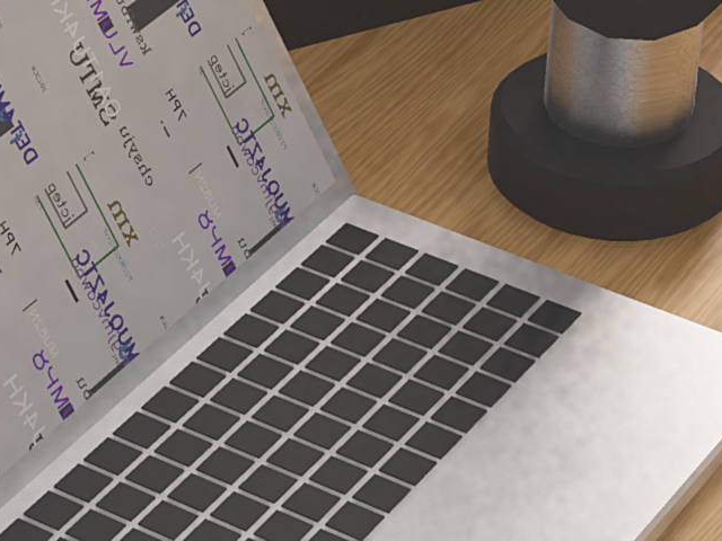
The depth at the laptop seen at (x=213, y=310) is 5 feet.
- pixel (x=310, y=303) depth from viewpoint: 5 feet
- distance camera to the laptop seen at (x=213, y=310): 5 feet
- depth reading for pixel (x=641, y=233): 5 feet
